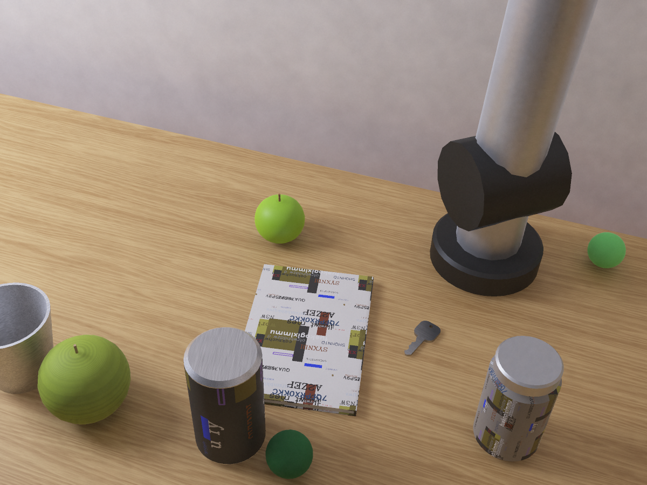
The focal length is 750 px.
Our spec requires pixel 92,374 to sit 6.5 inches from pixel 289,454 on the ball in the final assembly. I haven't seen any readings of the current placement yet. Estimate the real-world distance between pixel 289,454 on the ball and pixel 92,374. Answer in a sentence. The 3D distance between pixel 289,454 on the ball and pixel 92,374 comes to 7.5 inches.
